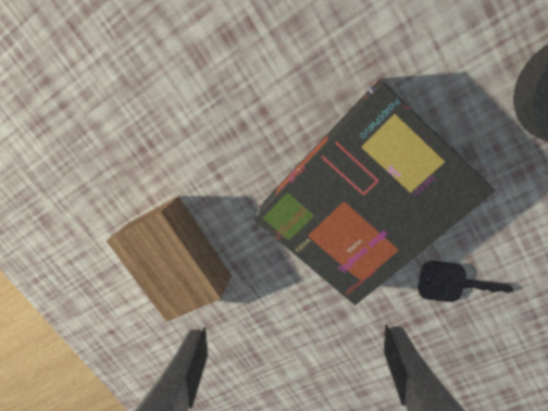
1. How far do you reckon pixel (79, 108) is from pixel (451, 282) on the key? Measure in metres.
0.254
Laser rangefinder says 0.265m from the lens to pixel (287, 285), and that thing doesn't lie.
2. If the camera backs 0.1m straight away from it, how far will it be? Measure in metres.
0.365
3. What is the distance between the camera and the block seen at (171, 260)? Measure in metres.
0.239
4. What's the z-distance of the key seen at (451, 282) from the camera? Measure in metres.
0.241
